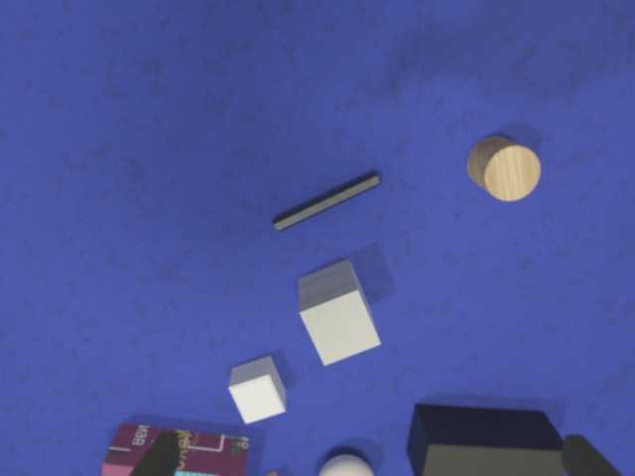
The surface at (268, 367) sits 13.3 inches from the camera.
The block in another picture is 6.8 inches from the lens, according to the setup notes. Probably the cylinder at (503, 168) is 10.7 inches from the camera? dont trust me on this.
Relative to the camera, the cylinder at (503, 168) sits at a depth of 11.2 inches.
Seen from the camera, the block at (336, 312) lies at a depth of 11.5 inches.
